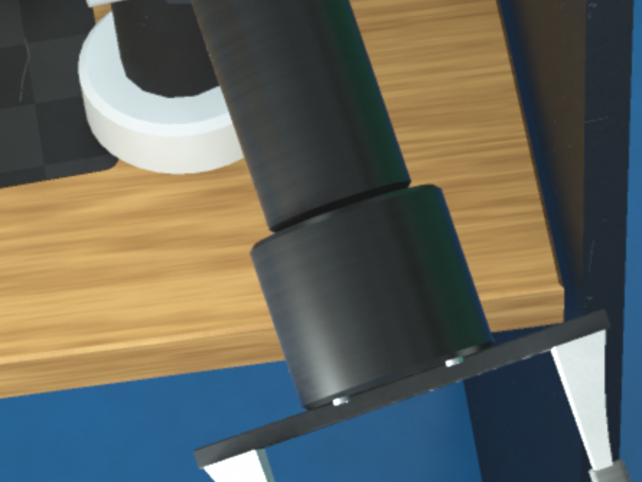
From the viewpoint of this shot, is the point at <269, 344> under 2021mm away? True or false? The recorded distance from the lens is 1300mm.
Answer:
true
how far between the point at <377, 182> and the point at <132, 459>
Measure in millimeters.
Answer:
1334
